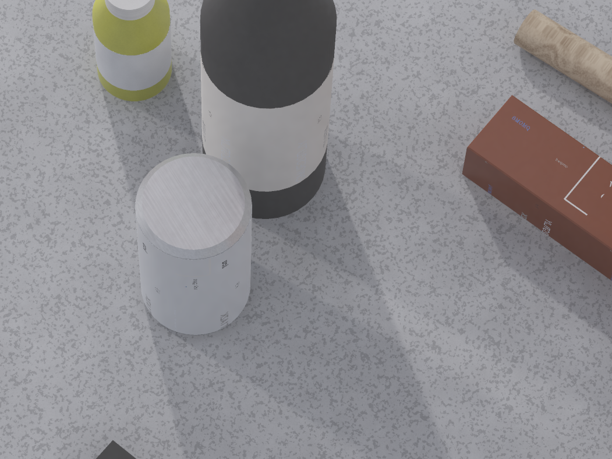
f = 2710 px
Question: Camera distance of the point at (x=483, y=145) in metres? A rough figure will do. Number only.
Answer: 1.6

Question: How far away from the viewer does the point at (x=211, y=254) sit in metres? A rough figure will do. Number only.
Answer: 1.5

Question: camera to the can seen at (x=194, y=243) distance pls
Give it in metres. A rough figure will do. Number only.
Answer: 1.5

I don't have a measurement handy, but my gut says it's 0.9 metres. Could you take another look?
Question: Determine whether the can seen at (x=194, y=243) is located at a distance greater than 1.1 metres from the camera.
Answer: Yes

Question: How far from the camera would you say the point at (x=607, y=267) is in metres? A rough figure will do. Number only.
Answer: 1.6

